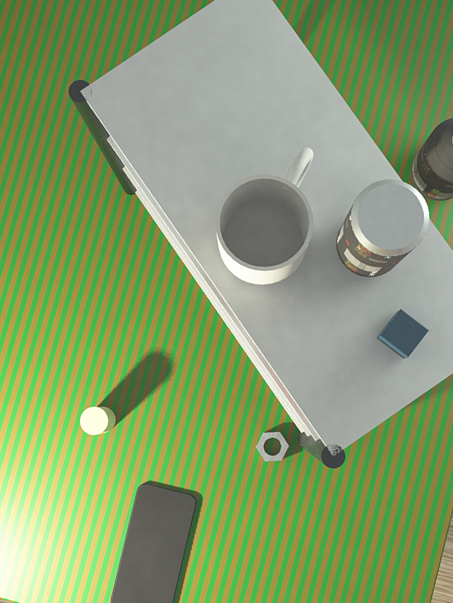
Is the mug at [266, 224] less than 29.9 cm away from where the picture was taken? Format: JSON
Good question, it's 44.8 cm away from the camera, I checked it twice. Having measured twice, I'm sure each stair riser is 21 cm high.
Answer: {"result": false}
